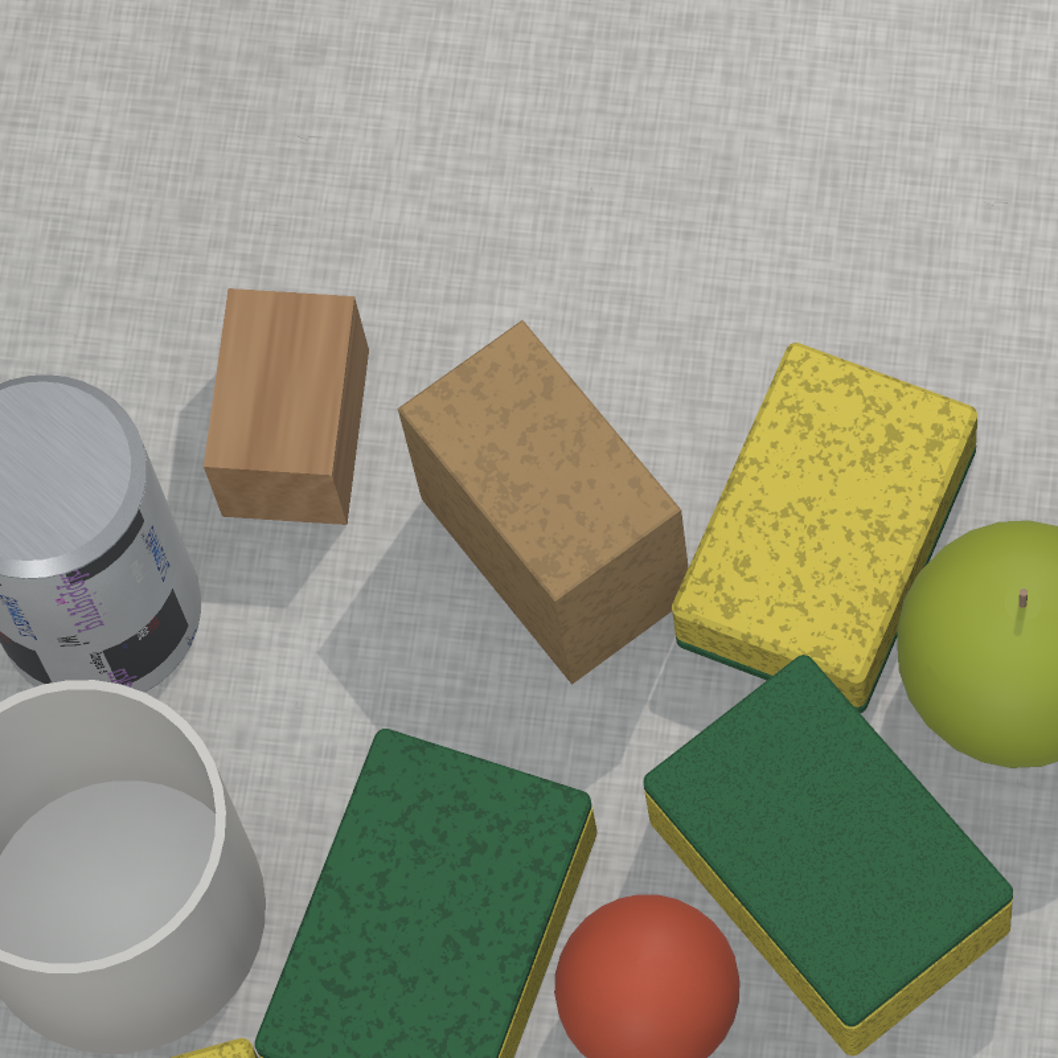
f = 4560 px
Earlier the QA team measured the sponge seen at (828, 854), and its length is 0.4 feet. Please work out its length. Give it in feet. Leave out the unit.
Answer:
0.4
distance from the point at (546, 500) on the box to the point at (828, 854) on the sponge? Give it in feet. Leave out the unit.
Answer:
0.5
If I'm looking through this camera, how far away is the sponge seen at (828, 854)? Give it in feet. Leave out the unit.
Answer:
5.2
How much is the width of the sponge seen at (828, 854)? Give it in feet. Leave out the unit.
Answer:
0.3
